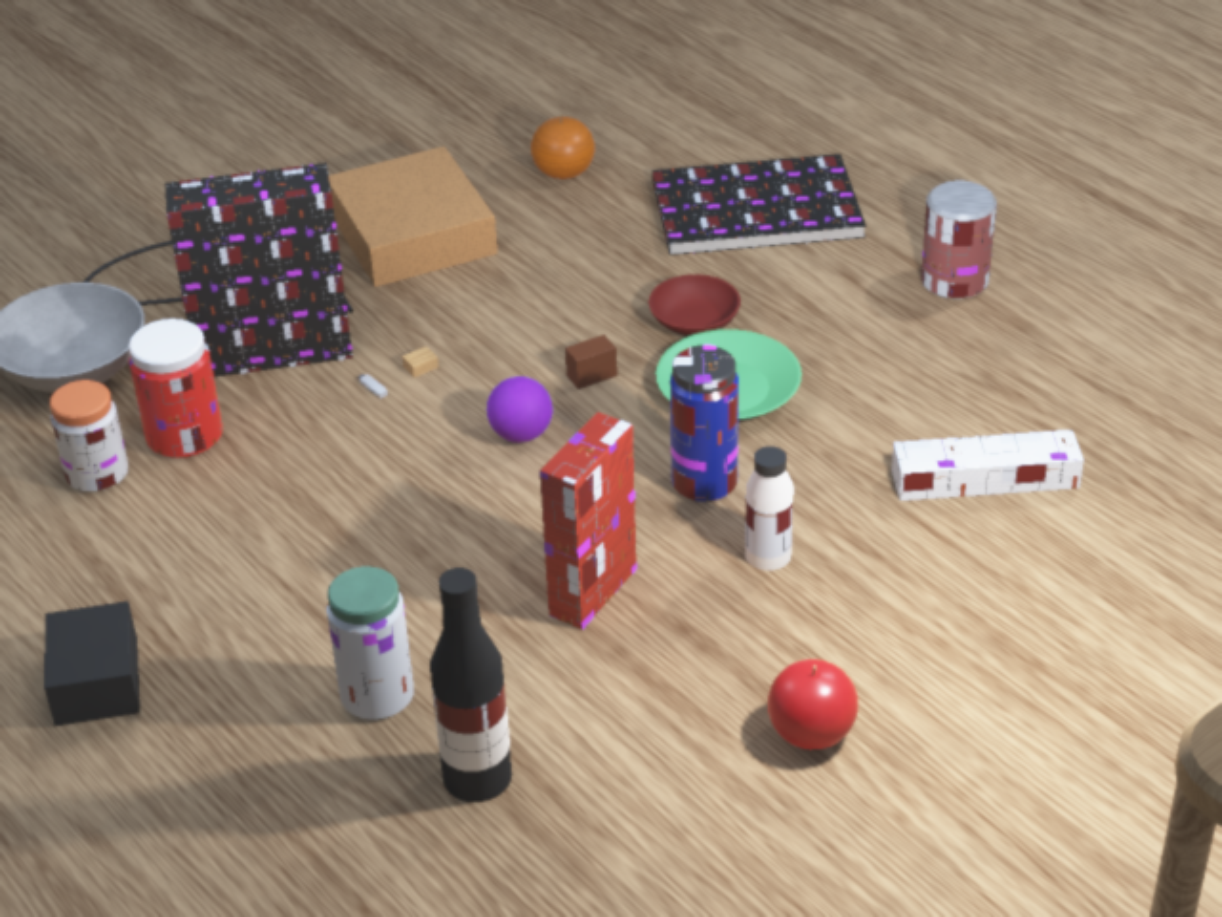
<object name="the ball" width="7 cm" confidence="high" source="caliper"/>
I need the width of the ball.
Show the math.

Real span ≈ 7.0 cm (from the question)
There's nothing to calculate: the width is 7.0 cm.
